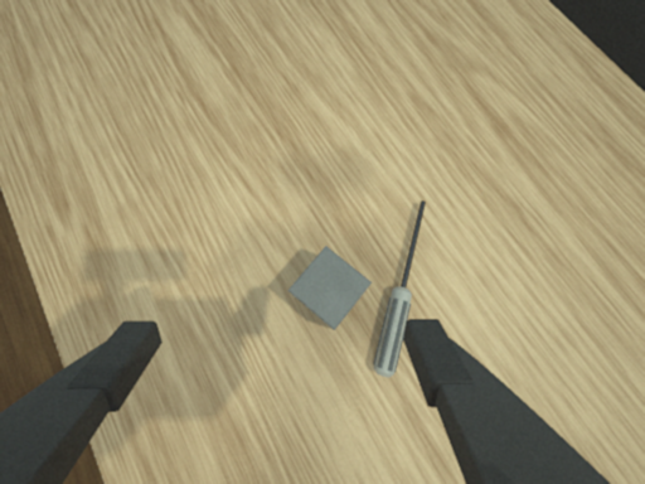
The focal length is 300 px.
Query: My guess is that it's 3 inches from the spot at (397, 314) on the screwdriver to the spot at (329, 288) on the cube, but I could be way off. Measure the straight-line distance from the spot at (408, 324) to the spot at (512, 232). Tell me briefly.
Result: 8.6 inches
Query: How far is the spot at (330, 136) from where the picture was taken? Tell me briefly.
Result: 11.1 inches.
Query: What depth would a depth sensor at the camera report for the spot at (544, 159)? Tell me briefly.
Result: About 10.9 inches from the camera.
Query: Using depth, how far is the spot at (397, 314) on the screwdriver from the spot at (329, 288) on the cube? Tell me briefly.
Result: About 2.3 inches.
